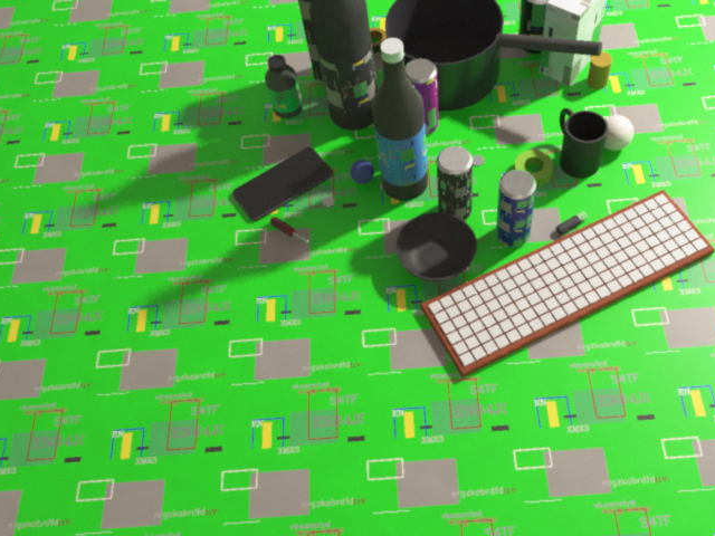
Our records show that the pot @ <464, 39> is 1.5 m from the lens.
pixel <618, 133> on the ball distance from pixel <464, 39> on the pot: 0.36 m
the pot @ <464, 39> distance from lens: 1.5 m
